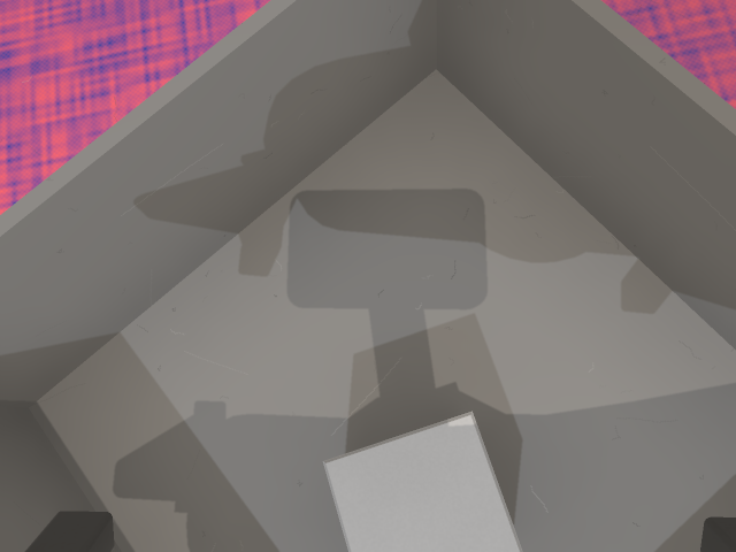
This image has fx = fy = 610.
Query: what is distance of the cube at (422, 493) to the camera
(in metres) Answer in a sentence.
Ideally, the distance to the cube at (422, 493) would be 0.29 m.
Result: It's about 0.14 m away.
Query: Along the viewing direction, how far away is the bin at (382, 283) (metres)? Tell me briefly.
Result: 0.19 m from the camera.
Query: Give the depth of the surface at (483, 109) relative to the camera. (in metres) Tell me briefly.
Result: 0.2 m from the camera.
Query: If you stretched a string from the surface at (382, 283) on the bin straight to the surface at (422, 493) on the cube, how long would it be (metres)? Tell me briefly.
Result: Roughly 0.07 m.
